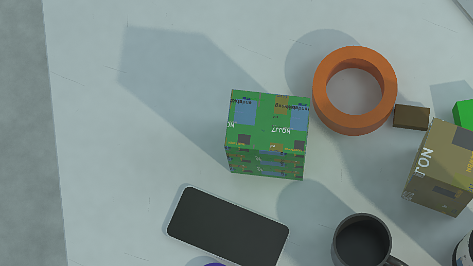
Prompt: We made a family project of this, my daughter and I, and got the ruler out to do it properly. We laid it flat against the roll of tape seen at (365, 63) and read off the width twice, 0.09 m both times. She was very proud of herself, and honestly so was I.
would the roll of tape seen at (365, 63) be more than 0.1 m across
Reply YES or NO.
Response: NO

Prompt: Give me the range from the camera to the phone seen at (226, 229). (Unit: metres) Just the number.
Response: 1.3

